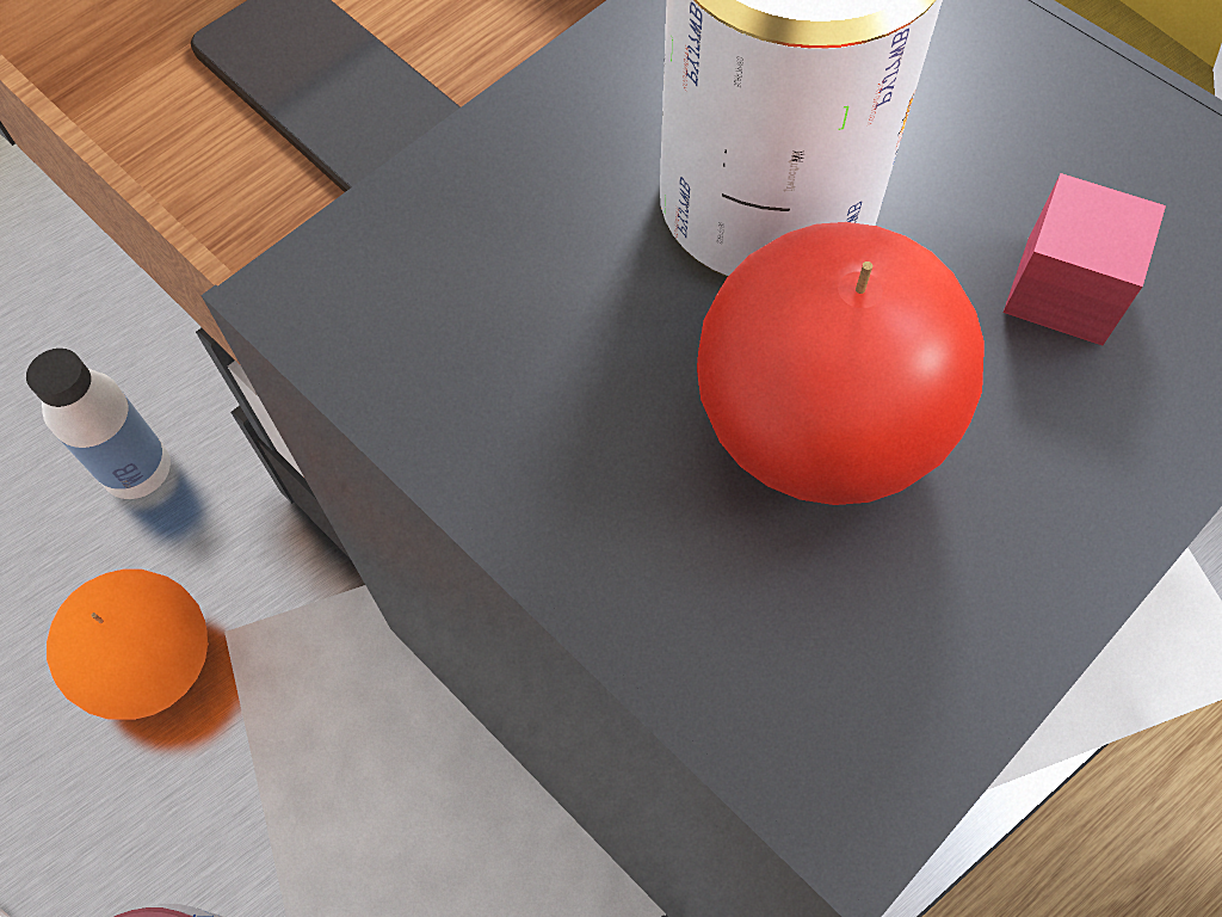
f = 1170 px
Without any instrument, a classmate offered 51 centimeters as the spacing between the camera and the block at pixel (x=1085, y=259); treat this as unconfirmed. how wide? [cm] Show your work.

Distance from the camera ≈ 35.1 cm
Edges: (1028, 240), (1144, 279)
Span in the image = √((1144 - 1028)² + (279 - 240)²) = 122 px
Actual span = distance from the camera · span in the image / focal length = 35.1 · 122 / 1170 = 3.7 cm
